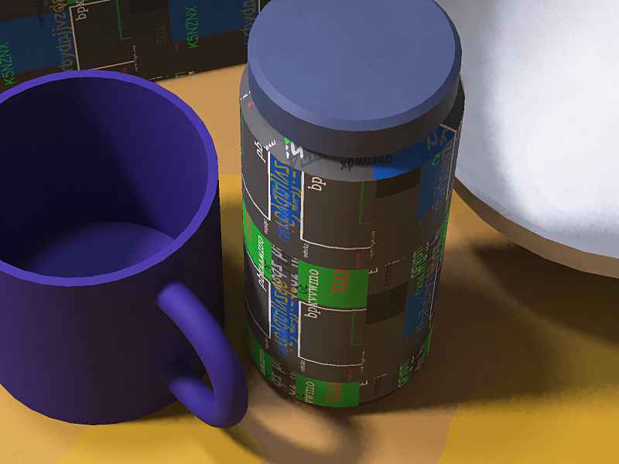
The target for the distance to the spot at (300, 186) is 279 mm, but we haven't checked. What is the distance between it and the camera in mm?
443 millimetres
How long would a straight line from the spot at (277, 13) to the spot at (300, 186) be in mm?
48 millimetres
